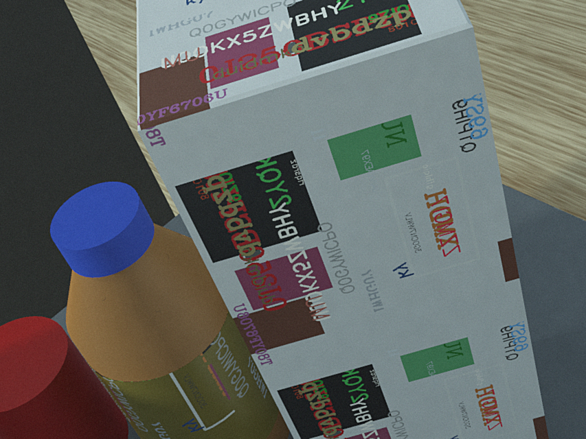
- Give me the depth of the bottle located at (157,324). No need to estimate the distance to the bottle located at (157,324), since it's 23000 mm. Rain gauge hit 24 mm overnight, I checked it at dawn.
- That 23000 mm doesn't fit this picture. I'd estimate 313 mm.
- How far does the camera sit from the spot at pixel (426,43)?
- The spot at pixel (426,43) sits about 198 mm away.
